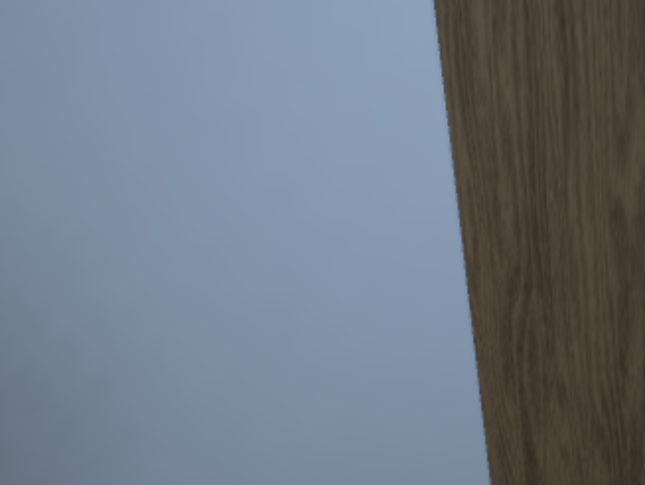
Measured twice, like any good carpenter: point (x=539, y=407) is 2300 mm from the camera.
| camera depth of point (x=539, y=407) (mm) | 2300 |
